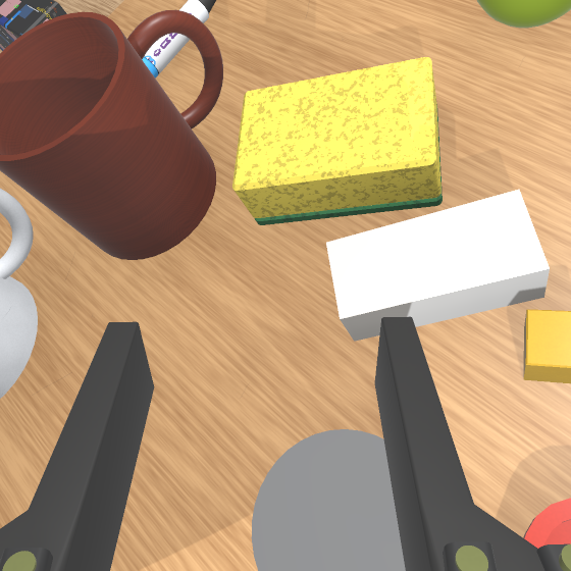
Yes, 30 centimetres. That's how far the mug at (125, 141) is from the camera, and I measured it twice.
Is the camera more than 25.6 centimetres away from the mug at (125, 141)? yes
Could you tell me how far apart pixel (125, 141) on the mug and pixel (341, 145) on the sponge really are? 11.5 centimetres
